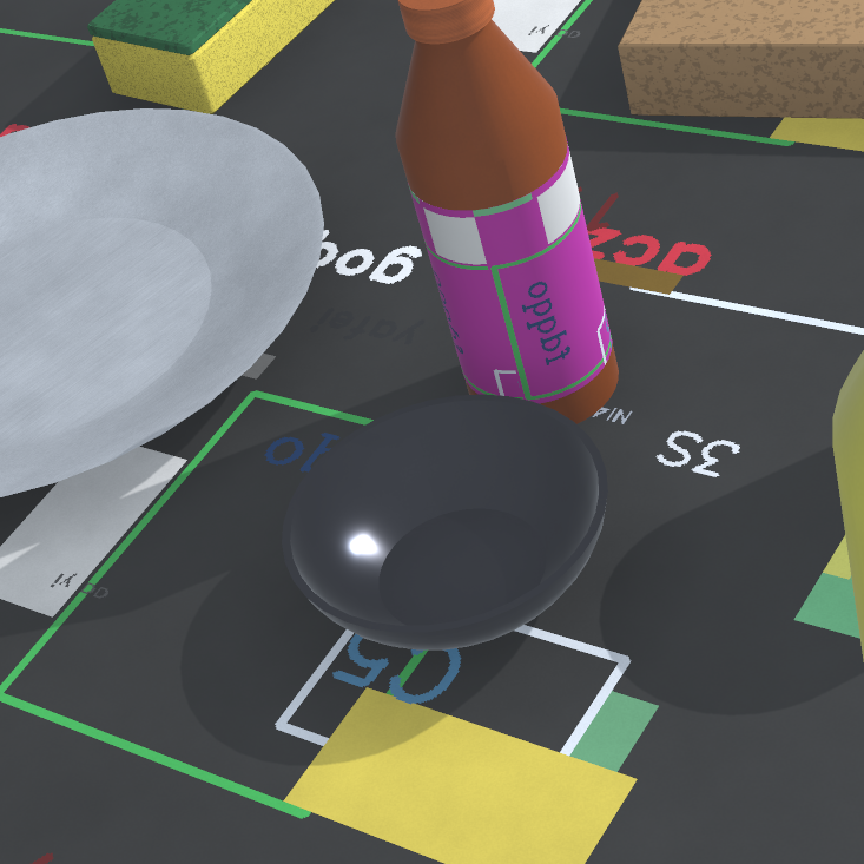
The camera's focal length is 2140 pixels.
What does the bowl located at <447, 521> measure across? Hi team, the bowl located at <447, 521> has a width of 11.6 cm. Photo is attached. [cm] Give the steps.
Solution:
Physical span ≈ 11.6 cm (your figure)
Answer: 11.6 cm
